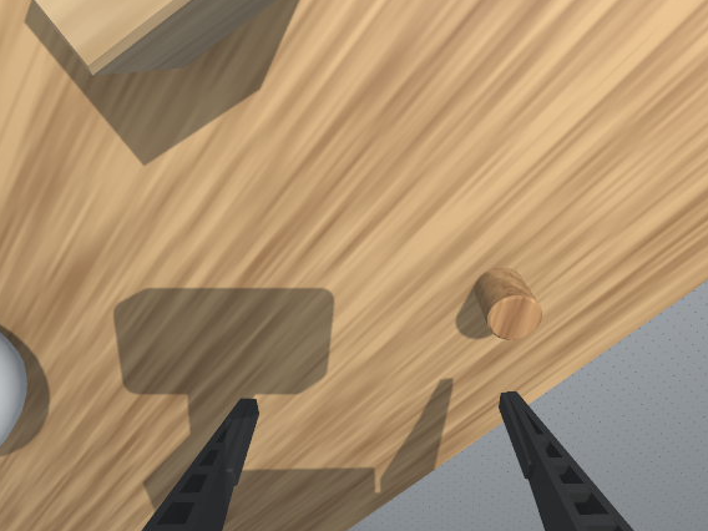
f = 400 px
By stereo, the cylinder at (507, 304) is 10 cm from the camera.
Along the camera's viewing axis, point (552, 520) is 7.3 cm out.
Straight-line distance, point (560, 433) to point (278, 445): 118.7 cm.
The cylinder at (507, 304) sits 10 cm from the camera.
